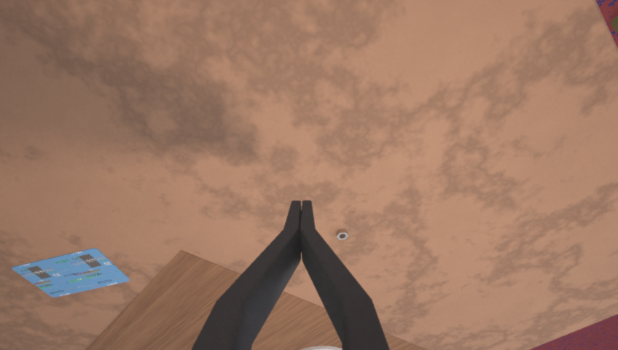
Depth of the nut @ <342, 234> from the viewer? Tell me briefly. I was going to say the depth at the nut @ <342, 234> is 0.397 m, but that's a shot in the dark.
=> Somewhere near 0.305 m.
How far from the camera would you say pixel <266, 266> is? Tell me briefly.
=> The depth is 0.12 m.
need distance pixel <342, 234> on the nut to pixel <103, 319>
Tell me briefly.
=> 0.291 m
